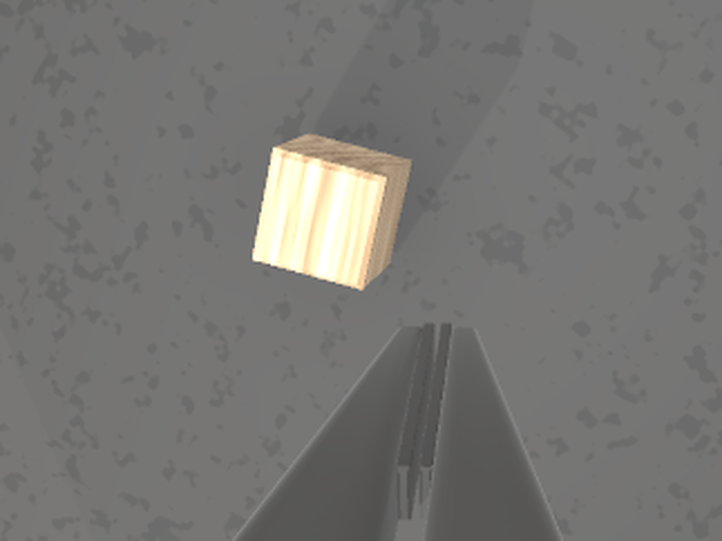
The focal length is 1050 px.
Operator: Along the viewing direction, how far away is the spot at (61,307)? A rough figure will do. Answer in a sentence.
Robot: It's 31 centimetres away.
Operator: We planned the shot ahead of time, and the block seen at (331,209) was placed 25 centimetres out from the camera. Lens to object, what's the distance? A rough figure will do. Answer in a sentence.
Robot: No need to estimate: it's 25 centimetres.
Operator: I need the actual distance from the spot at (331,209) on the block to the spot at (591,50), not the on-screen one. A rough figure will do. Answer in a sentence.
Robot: I get 7 centimetres.
